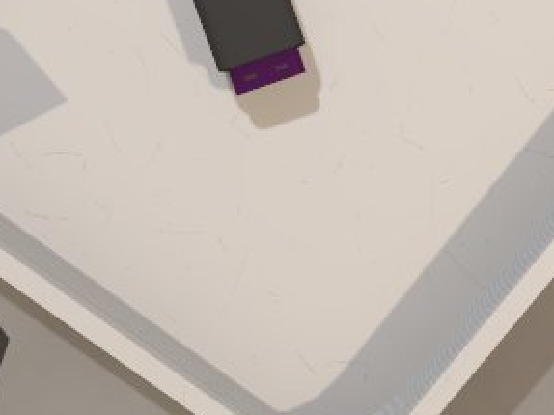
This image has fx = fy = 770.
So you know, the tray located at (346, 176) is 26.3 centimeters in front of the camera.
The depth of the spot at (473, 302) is 26.7 centimeters.
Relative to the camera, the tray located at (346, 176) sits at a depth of 26.3 centimeters.
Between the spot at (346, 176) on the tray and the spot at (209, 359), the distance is 8.2 centimeters.
